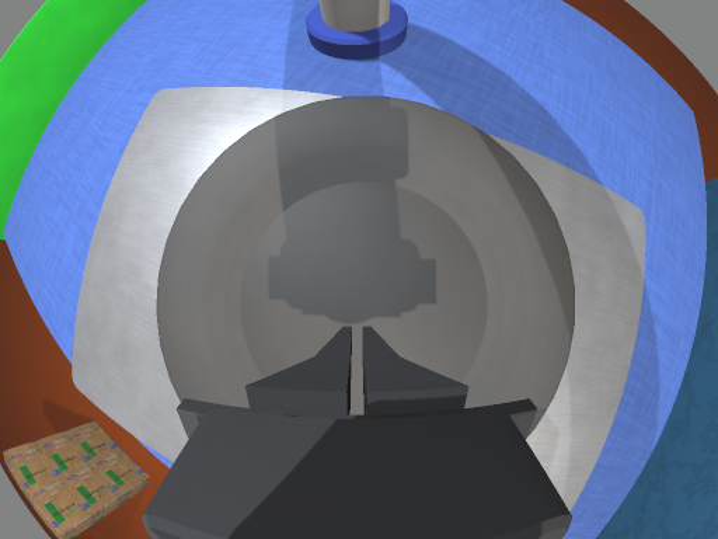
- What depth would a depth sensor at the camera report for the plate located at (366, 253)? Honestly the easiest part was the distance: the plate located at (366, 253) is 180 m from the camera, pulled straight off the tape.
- That 180 m doesn't fit this picture. I'd estimate 175 millimetres.
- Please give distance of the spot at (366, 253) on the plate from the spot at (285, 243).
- 51 millimetres
